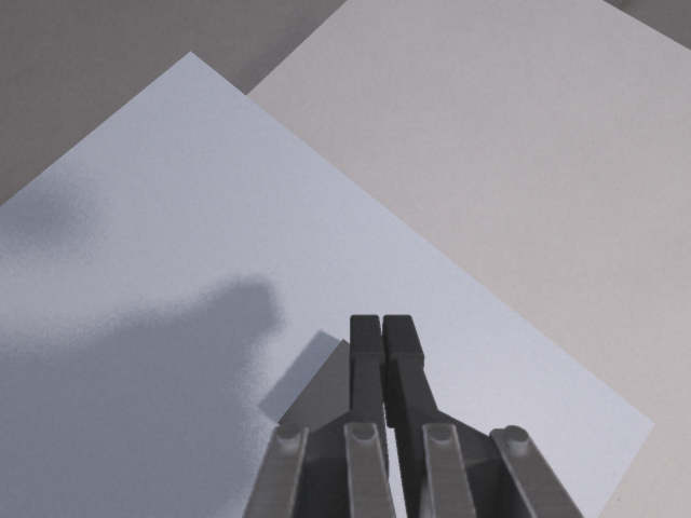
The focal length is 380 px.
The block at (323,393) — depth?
0.214 m

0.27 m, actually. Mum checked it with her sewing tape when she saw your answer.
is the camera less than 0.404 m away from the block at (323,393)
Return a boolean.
True

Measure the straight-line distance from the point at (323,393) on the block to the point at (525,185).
0.262 m

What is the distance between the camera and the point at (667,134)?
0.374 m

